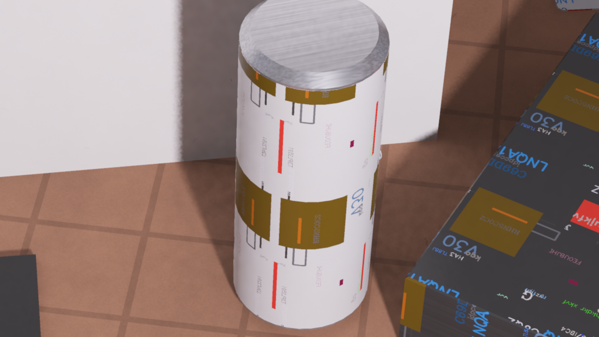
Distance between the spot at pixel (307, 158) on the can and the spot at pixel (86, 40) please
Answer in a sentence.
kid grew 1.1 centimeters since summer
Between the spot at pixel (307, 158) on the can and the spot at pixel (86, 40), the distance is 12.6 centimeters.
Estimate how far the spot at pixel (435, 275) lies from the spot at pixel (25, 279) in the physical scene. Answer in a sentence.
The segment joining the spot at pixel (25, 279) and the spot at pixel (435, 275) has a length of 16.2 centimeters.
